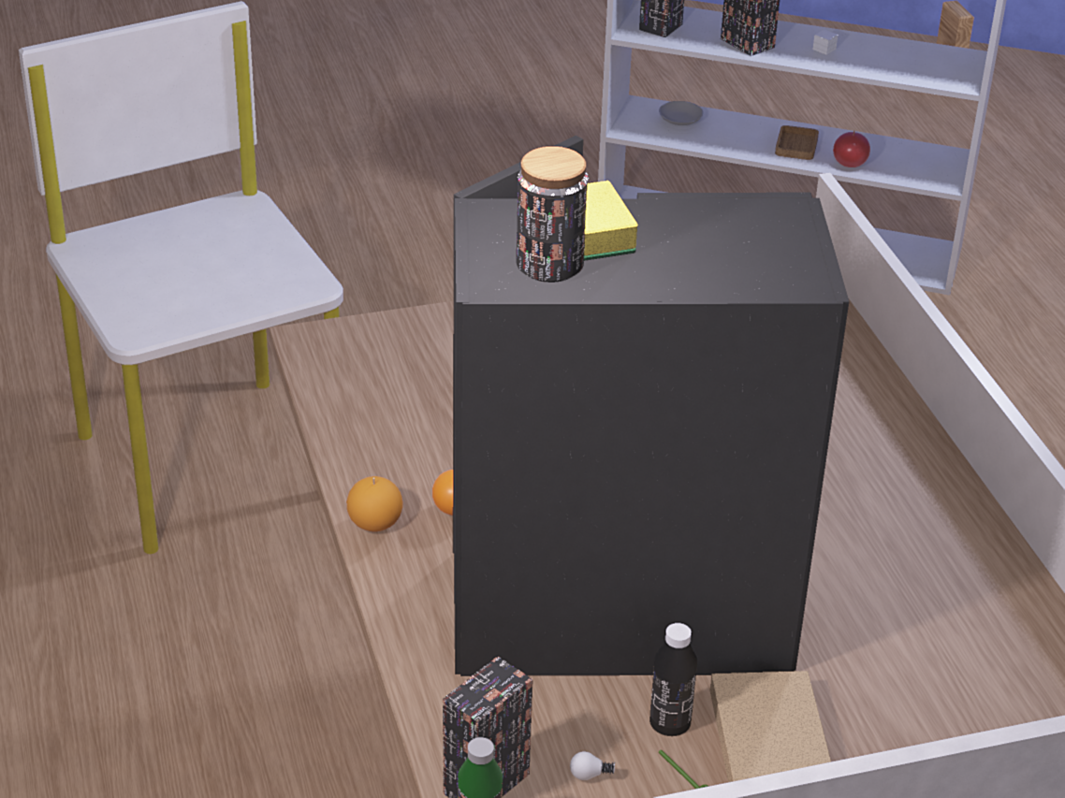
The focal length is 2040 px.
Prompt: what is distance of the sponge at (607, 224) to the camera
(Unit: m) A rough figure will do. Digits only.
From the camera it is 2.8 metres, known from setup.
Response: 2.8

